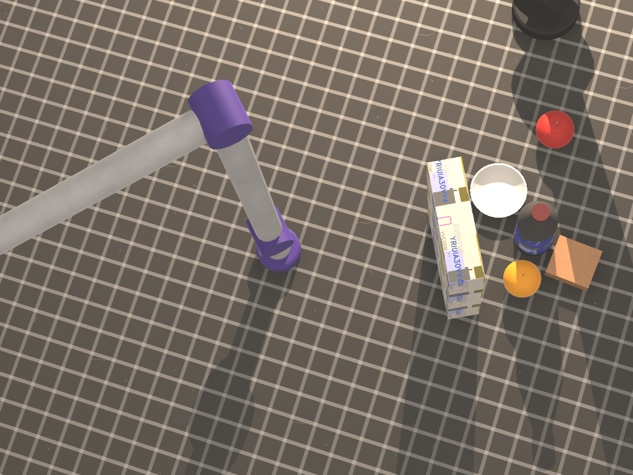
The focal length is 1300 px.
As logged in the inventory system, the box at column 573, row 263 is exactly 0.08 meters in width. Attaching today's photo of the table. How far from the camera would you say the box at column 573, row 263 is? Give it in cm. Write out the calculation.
Actual size = 8.0 cm (as stated)
Edge pixels: (552, 254), (594, 271)
Size in pixels = sqrt((594 - 552)**2 + (271 - 254)**2) = 45 px
Depth = focal length * actual size / size in pixels = 1300 * 8.0 / 45 = 231.1 cm
